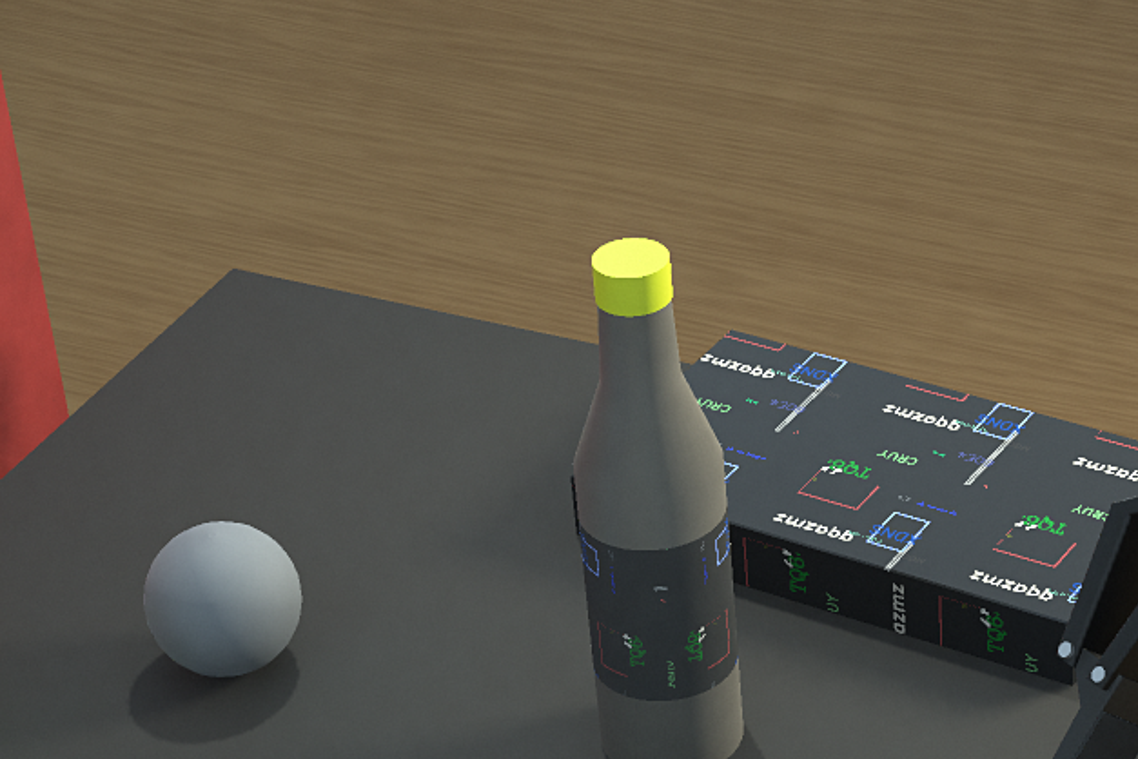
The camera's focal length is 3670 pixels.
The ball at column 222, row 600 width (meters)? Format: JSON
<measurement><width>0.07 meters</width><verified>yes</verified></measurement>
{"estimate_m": 0.07}
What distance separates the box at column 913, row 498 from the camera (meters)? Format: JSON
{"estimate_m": 1.75}
